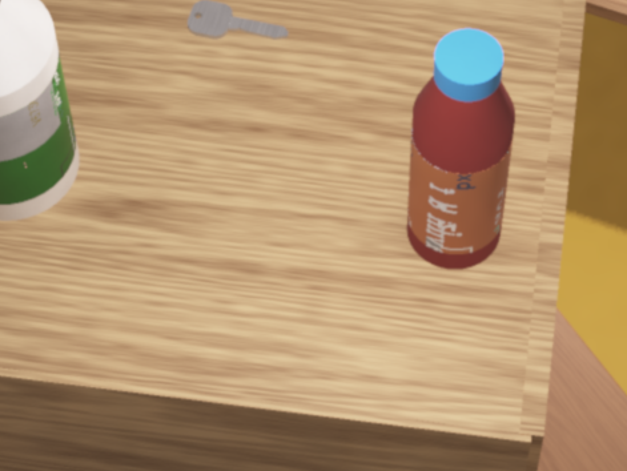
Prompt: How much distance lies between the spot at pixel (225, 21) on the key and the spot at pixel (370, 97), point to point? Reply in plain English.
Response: ~90 millimeters

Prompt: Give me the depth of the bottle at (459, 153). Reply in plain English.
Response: The depth is 919 millimeters.

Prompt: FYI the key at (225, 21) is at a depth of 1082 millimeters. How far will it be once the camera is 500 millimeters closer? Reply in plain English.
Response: That comes to 582 millimeters.

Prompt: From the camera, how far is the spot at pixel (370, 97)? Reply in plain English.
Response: 1059 millimeters from the camera.

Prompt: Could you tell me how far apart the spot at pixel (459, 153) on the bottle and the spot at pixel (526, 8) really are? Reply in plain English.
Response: It comes to 195 millimeters.

